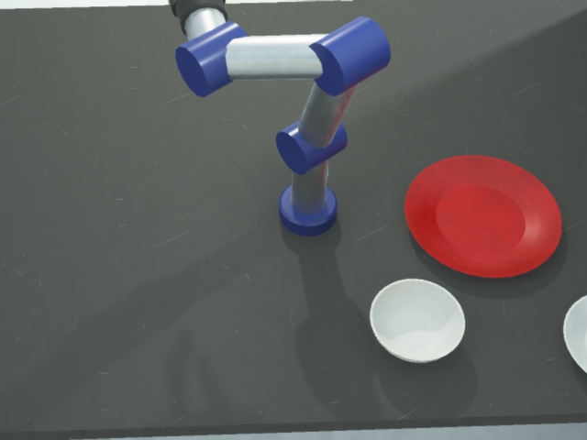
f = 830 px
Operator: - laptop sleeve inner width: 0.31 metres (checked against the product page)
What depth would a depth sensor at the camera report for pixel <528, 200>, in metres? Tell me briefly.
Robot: Somewhere near 1.4 metres.
